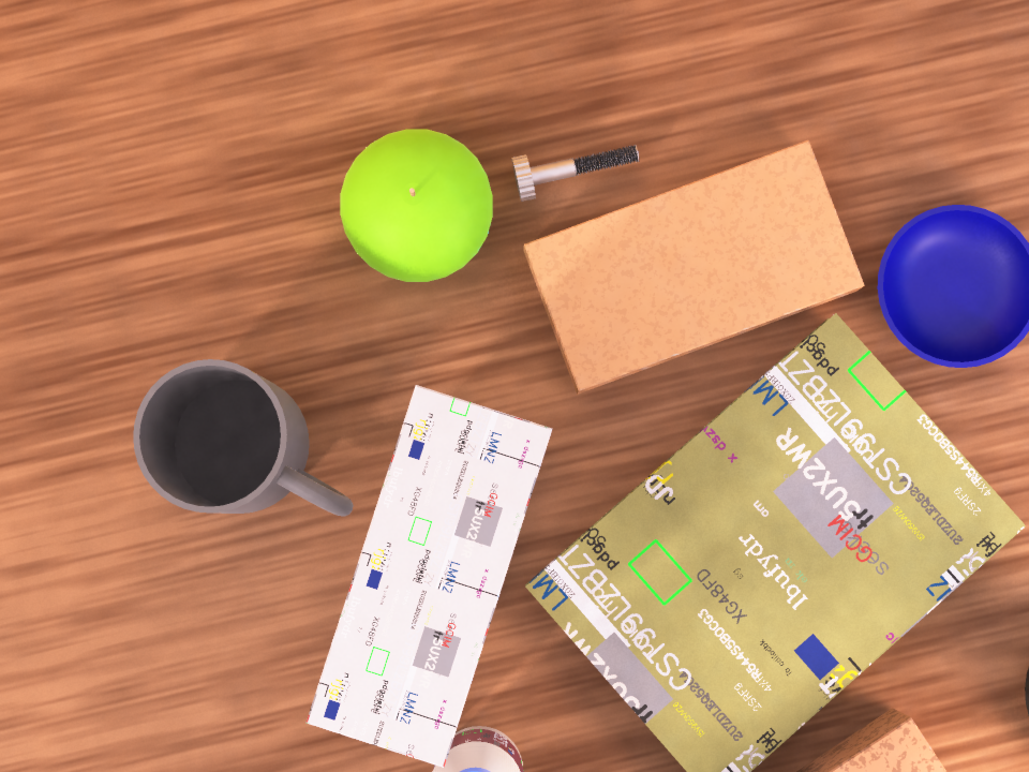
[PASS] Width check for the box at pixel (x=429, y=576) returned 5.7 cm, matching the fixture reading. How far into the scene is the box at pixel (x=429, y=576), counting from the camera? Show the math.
True size ≈ 5.7 cm (from the question)
Edge pixels: (361, 554), (498, 598)
Size in pixels = sqrt((498 - 361)^2 + (598 - 554)^2) = 144 px
Focal length ≈ 1960 px
Depth = focal length * true size / size in pixels = 1960 * 5.7 / 144 = 77.6 cm
